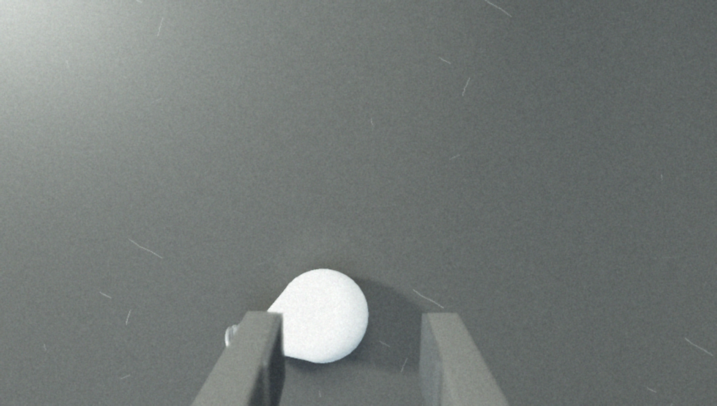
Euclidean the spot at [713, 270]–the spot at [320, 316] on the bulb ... 26 centimeters
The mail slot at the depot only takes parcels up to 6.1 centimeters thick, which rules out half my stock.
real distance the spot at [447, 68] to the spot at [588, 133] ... 10 centimeters
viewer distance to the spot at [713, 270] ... 33 centimeters
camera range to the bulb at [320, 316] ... 28 centimeters
